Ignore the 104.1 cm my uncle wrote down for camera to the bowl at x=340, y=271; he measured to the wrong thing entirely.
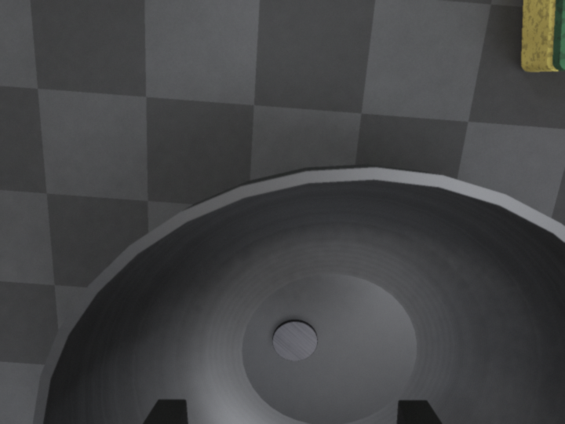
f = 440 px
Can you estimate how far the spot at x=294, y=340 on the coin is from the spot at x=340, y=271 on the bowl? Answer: ~3.7 cm
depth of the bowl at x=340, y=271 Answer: ~18.1 cm
